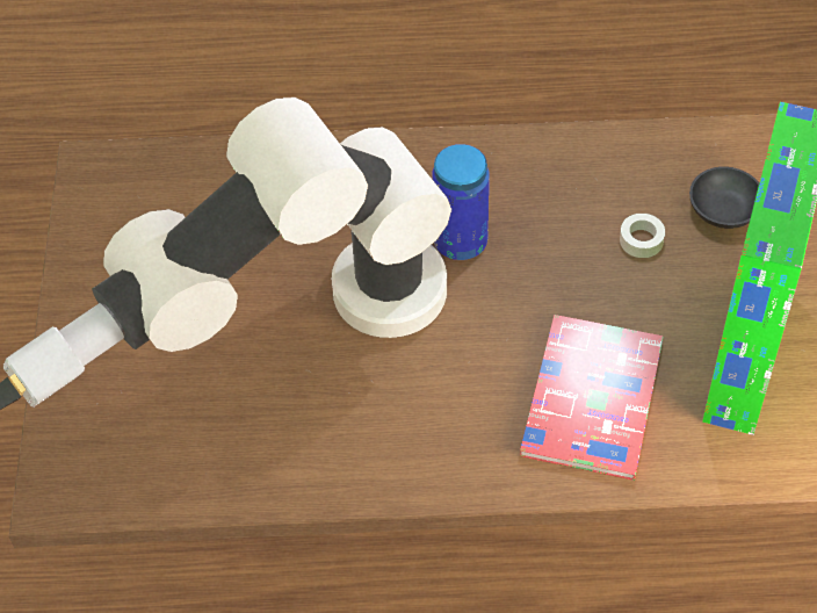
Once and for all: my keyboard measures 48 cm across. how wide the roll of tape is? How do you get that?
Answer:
Distance ≈ 188.1 cm
Opposite edges: (620, 235), (664, 235)
Apparent size = 664 - 620 = 44 px
Focal length ≈ 1610 px
Physical size = distance · apparent size / focal length = 188.1 · 44 / 1610 = 5.1 cm
